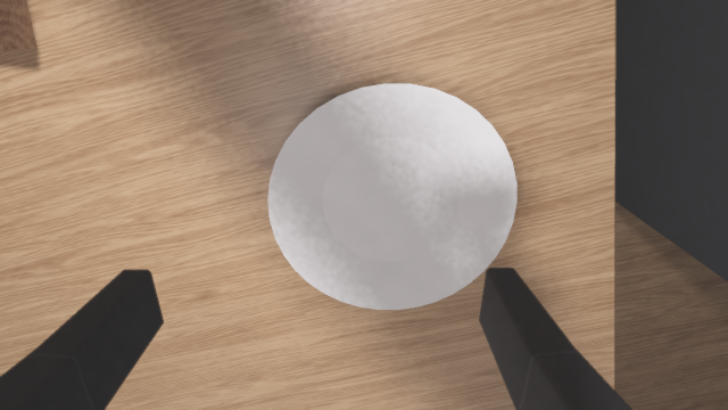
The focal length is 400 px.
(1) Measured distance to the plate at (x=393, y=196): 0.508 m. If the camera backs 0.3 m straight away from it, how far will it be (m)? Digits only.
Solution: 0.808
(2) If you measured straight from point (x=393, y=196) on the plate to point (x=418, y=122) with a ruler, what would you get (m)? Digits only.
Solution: 0.1
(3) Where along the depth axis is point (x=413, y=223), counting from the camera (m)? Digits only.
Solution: 0.525
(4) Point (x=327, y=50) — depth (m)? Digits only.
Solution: 0.44
